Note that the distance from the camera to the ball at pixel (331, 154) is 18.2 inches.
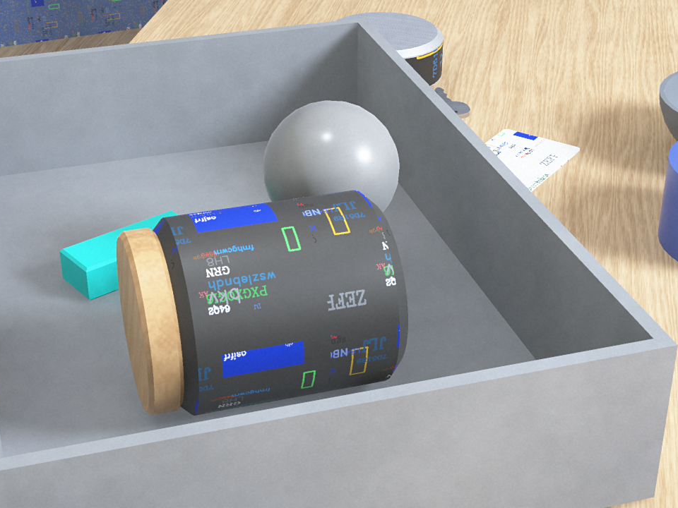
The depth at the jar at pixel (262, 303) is 16 inches.
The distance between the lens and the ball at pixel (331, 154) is 18.2 inches.
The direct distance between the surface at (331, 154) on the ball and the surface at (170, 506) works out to 6.1 inches.
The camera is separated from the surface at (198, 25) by 30.6 inches.
